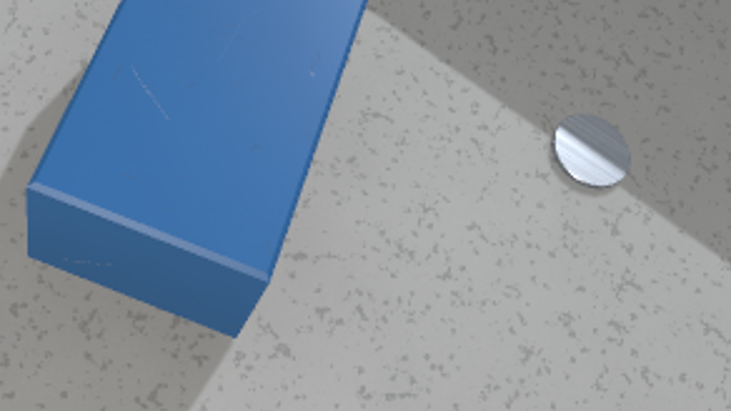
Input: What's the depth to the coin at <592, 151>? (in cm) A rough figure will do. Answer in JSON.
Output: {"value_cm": 27}
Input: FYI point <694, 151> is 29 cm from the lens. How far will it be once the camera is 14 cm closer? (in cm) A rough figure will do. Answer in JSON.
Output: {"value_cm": 15}
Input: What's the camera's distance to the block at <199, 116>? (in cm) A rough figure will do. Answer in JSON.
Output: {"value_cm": 21}
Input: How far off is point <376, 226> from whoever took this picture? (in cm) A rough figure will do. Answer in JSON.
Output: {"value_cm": 25}
